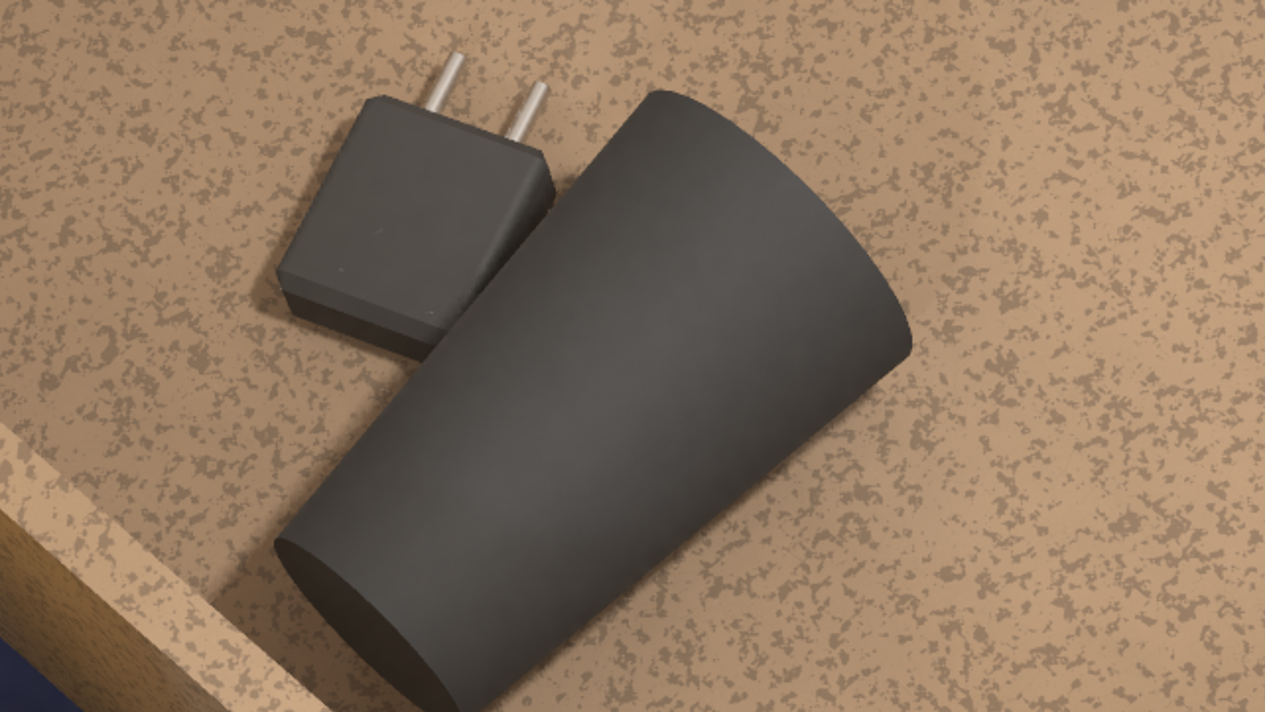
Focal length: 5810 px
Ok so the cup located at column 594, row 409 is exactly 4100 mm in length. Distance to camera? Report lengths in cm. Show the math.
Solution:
4100 mm can't be right, so I'll go by the picture.
Actual size ≈ 12.5 cm
Edge pixels: (354, 650), (812, 191)
Size in pixels = √((812 - 354)² + (650 - 191)²) = 648 px
Distance = focal length × actual size / size in pixels = 5810 × 12.5 / 648 = 112.1 cm
